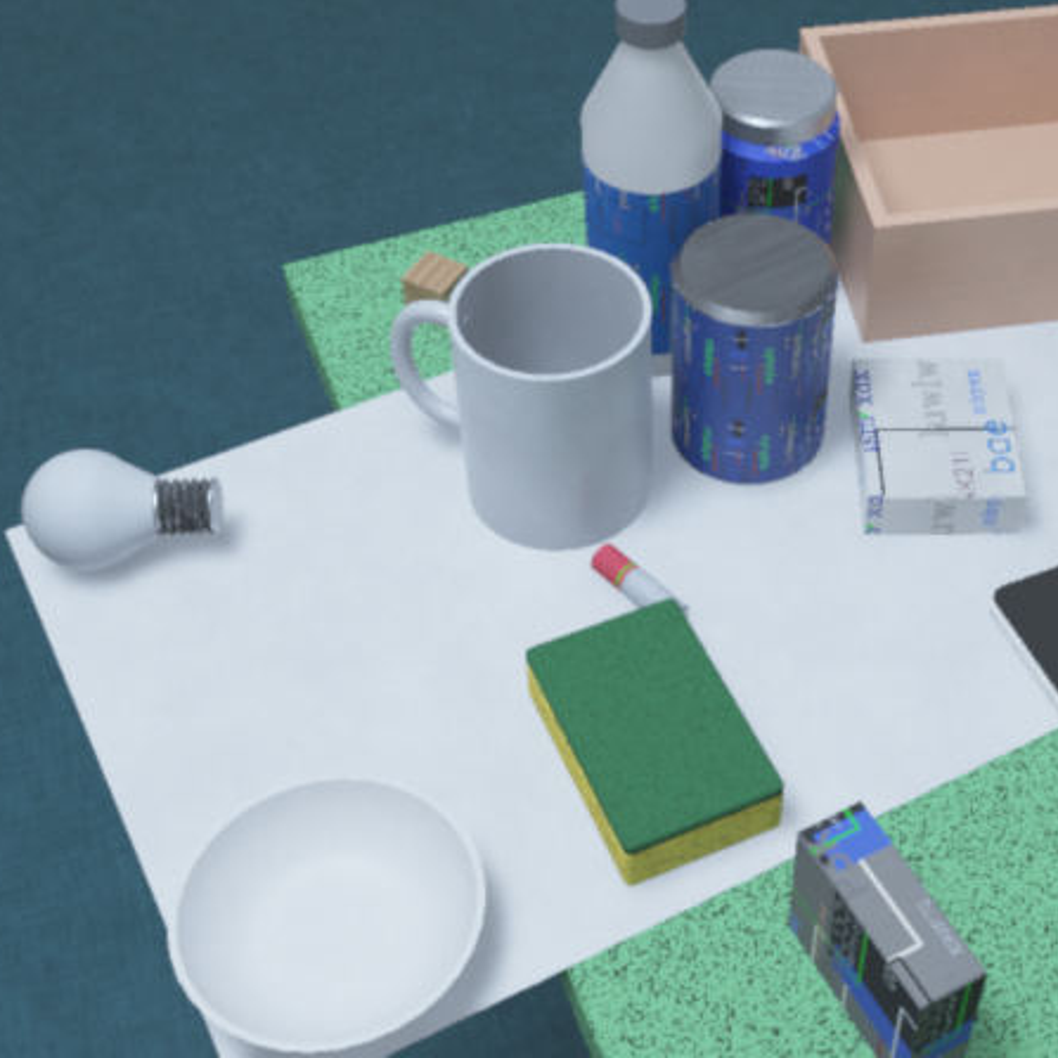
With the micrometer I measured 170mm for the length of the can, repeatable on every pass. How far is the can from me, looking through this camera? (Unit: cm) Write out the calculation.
Physical size: about 17.0 cm (from the question)
Edges: (753, 214), (753, 484)
Size in the image = 484 - 214 = 270 px
Focal length: about 1870 px
Depth = focal length * physical size / size in the image = 1870 * 17.0 / 270 = 117.7 cm
